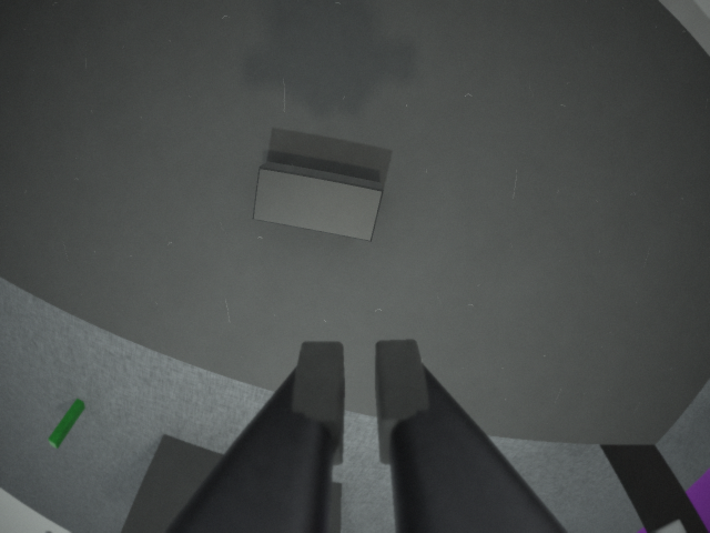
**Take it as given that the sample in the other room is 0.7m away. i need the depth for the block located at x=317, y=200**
I'd estimate 0.238m.

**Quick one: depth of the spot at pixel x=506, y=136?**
It's about 0.246m away.

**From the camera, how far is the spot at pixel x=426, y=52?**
Roughly 0.222m from the viewpoint.

